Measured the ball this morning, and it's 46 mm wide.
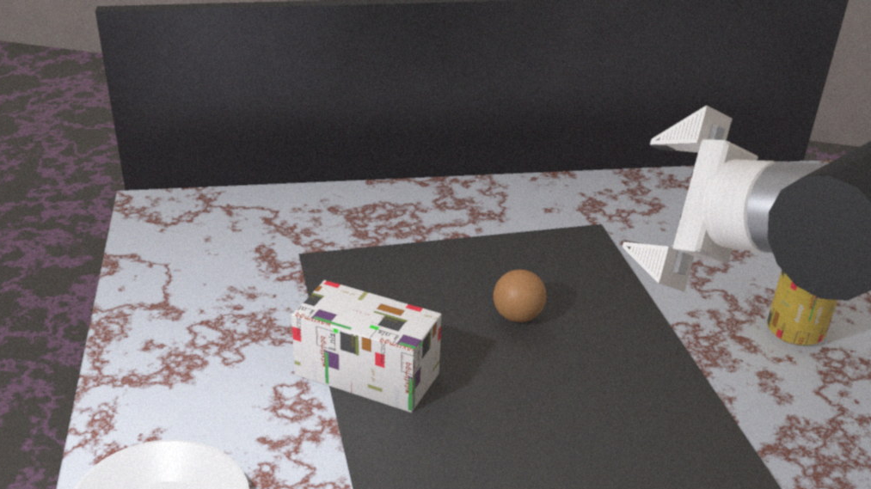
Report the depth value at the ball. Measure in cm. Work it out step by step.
True size = 4.6 cm (as stated)
Endpoints: (493, 296), (545, 296)
Apparent size = 545 - 493 = 52 px
Focal length ≈ 1040 px
Distance from the camera = focal length × true size / apparent size = 1040 × 4.6 / 52 = 92.0 cm
